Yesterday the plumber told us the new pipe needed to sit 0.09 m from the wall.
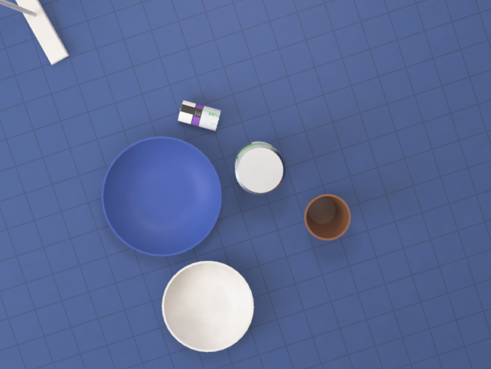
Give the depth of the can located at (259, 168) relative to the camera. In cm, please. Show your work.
True span ≈ 7.3 cm
Endpoints: (235, 168), (285, 168)
Apparent span = 285 − 235 = 50 px
Focal length ≈ 920 px
Depth = focal length × true span / apparent span = 920 × 7.3 / 50 = 134.3 cm
